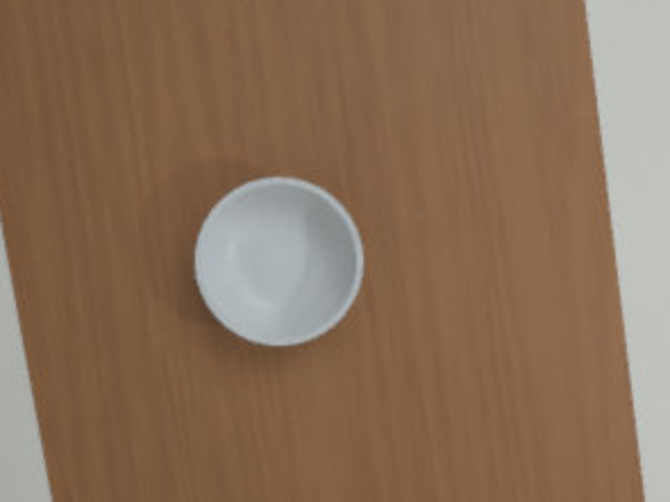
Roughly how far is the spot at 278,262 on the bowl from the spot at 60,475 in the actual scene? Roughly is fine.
Estimated: 0.16 m.
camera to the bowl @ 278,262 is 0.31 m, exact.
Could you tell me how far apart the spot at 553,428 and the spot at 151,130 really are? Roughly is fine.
It comes to 0.25 m.
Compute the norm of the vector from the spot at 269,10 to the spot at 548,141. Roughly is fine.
It comes to 0.15 m.
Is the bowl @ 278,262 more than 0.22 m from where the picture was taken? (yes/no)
Yes
